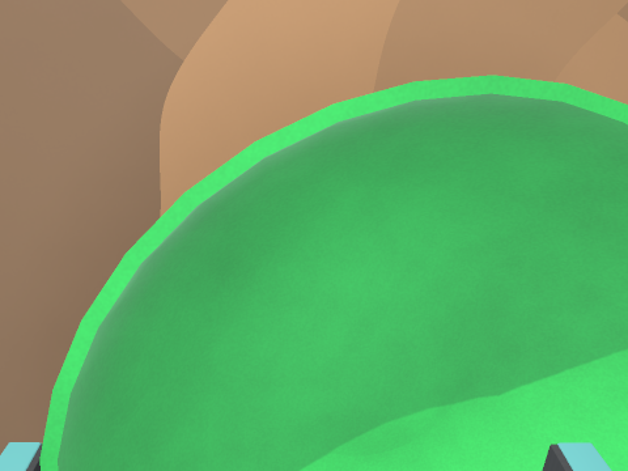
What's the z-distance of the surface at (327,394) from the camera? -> 5.8 in
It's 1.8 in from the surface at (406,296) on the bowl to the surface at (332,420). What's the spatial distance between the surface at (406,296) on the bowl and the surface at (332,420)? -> 1.8 in
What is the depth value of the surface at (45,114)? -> 4.6 in
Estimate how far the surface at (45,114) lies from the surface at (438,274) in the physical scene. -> 4.5 in
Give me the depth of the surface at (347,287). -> 5.6 in
